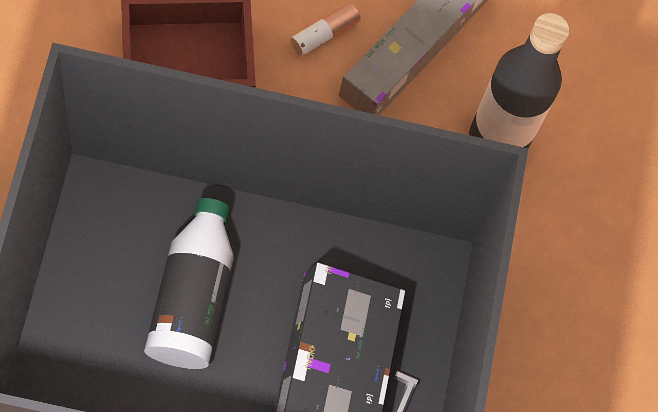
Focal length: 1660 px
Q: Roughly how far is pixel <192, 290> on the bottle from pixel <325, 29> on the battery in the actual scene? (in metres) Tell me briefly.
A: Estimated: 0.31 m.
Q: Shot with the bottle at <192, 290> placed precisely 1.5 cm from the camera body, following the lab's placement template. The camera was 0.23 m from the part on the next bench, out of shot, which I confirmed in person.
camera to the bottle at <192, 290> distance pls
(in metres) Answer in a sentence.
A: That 1.5 cm doesn't fit this picture. I'd estimate 1.46 m.
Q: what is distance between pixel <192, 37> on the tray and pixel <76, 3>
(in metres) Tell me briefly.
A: Around 0.12 m.
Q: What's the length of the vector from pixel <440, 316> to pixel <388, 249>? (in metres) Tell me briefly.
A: About 0.08 m apart.
